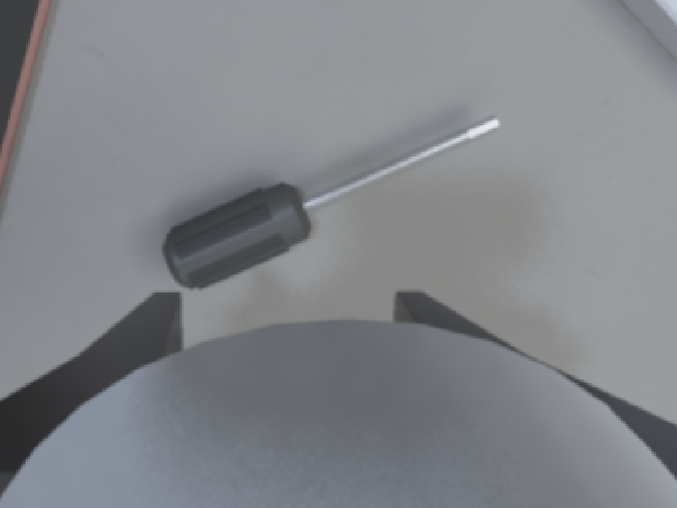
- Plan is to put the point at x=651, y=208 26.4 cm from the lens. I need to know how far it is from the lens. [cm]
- I'd estimate 26.7 cm.
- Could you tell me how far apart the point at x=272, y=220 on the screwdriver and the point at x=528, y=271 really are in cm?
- Just about 9.8 cm.
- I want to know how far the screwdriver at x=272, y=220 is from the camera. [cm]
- 22.3 cm from the camera.
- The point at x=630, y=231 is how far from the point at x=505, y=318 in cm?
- Roughly 5.2 cm.
